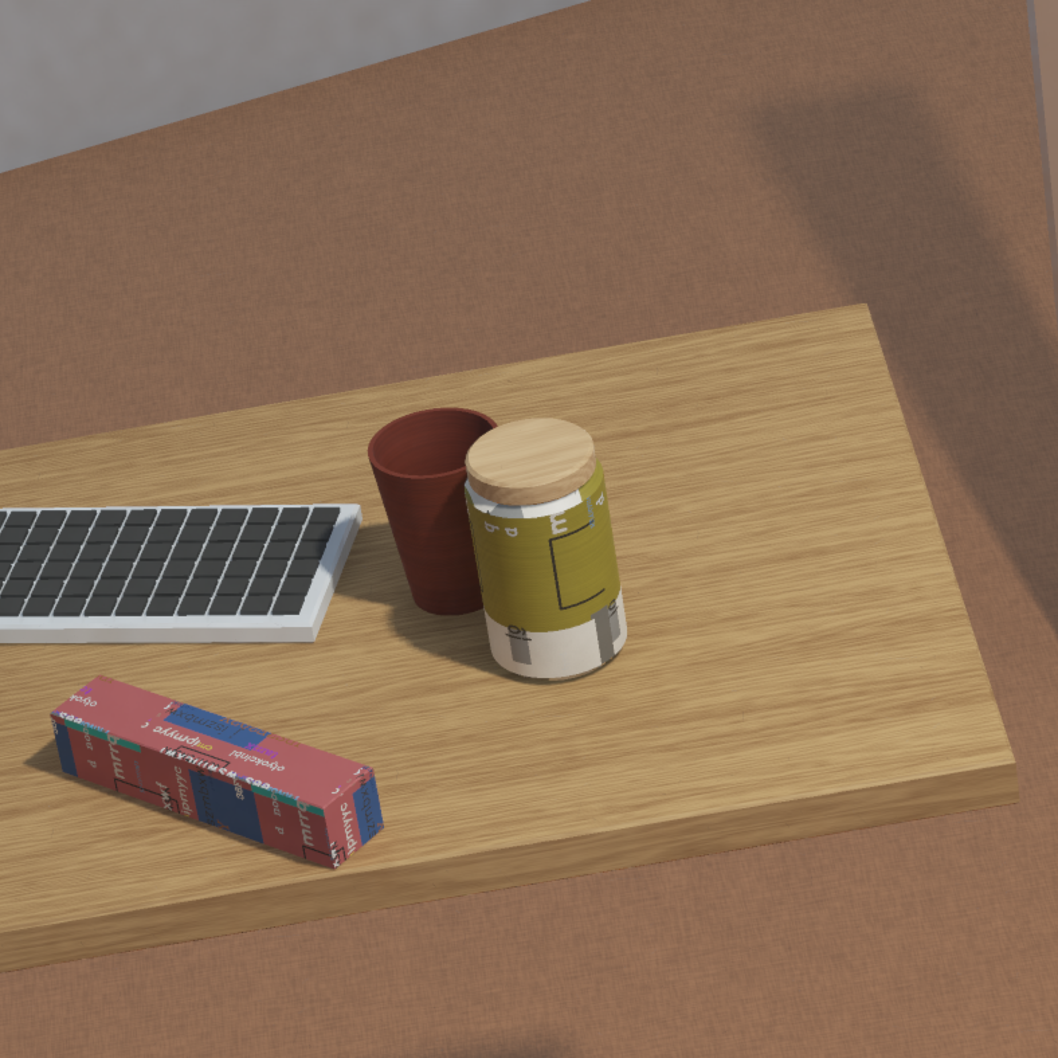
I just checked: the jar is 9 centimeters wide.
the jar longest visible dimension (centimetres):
17
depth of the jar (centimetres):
340
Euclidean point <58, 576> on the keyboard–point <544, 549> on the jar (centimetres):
41
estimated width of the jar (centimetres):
9
